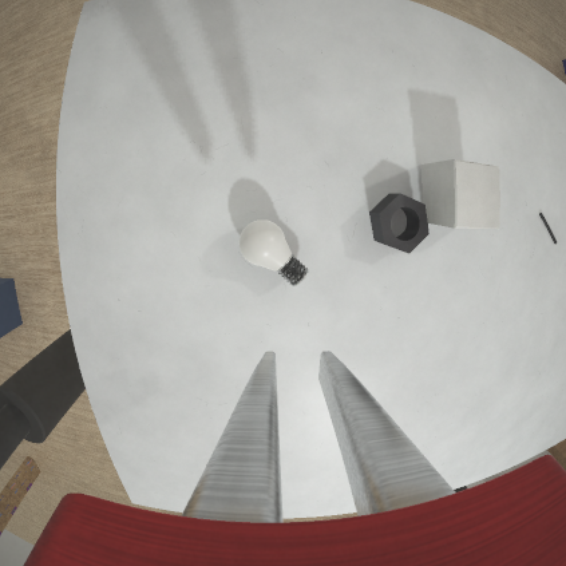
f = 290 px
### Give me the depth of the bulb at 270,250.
7.2 inches.

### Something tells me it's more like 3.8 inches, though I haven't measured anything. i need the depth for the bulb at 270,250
7.2 inches.

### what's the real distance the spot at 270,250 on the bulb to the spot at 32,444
83.2 inches.

